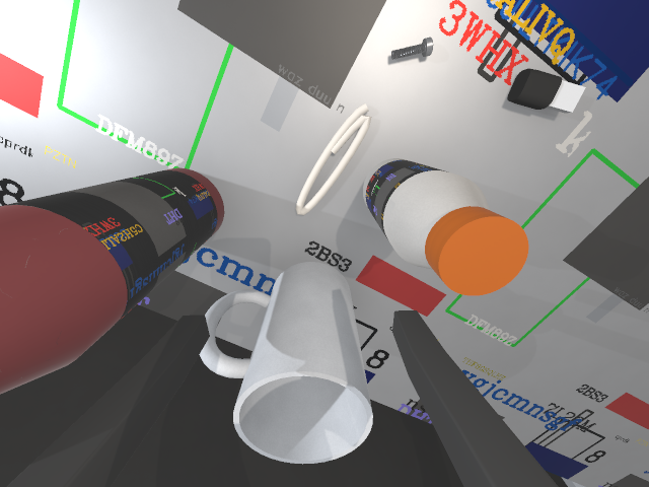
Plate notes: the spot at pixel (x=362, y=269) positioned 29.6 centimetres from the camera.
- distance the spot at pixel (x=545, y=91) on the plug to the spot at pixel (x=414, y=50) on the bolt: 11.4 centimetres
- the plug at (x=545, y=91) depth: 21.3 centimetres
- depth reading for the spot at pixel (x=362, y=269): 29.6 centimetres
